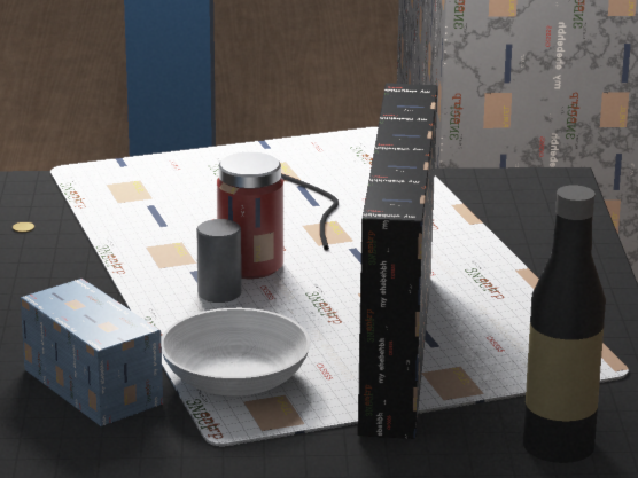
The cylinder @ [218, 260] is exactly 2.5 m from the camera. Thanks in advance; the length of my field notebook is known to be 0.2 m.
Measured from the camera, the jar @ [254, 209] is 2.5 m away.
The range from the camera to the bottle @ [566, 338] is 2.1 m.
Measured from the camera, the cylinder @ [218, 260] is 2.5 m away.
